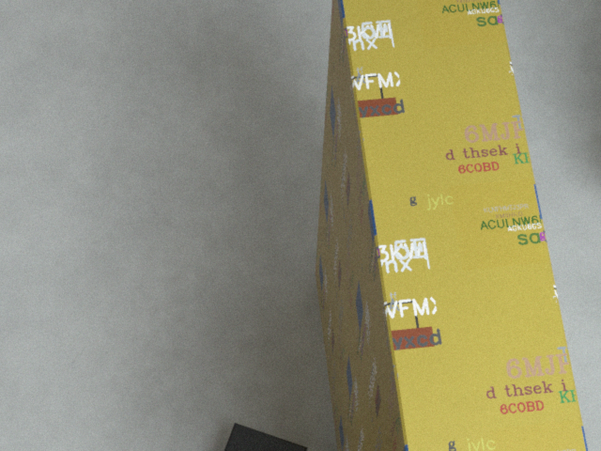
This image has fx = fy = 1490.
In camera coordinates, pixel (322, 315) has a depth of 0.735 metres.
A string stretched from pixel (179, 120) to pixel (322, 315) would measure 0.139 metres.
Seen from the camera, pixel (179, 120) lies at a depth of 0.796 metres.
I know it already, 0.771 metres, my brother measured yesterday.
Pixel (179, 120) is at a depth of 0.771 metres.
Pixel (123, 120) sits 0.771 metres from the camera.
